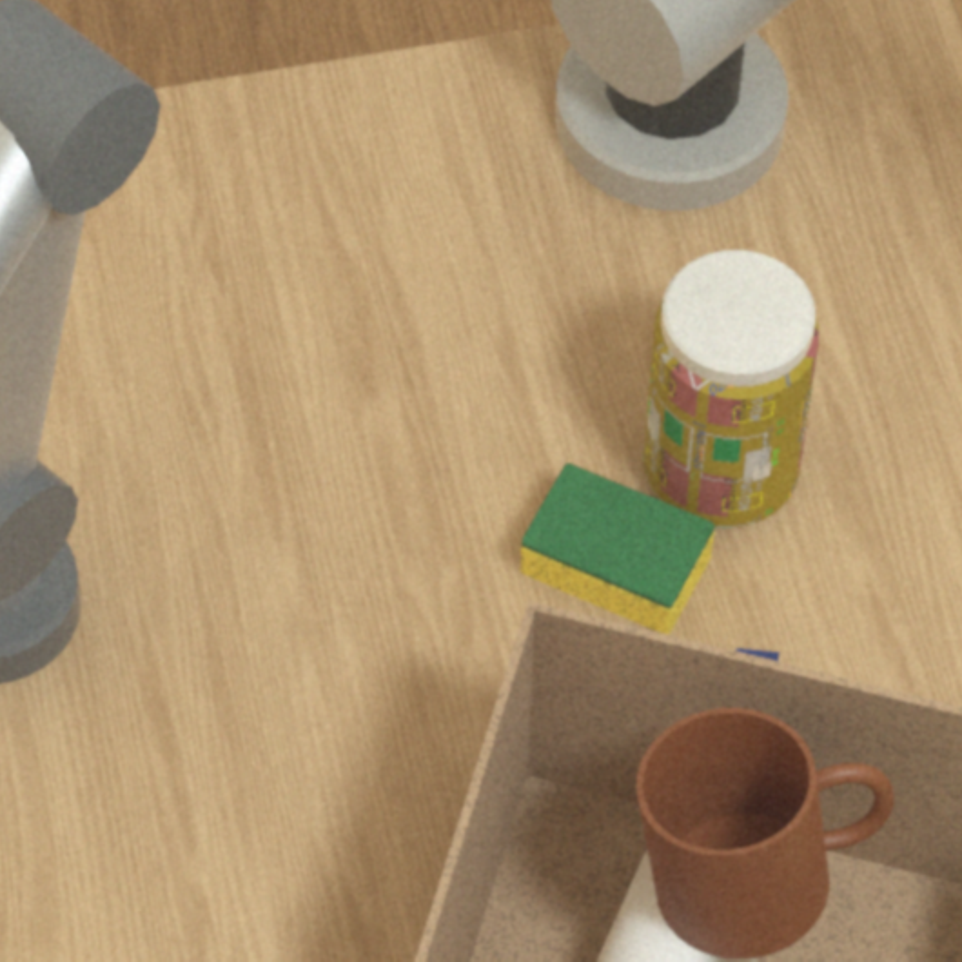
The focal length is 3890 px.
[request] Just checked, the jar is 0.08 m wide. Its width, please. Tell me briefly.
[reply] The true width of the jar is 0.08 m.
